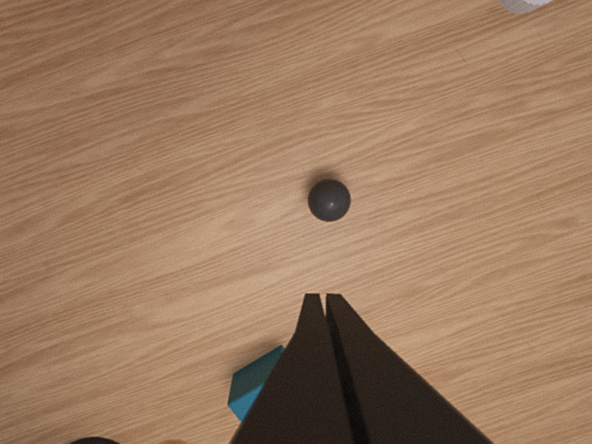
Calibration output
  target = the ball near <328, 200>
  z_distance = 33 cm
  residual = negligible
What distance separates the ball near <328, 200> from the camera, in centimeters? That's 33 cm.
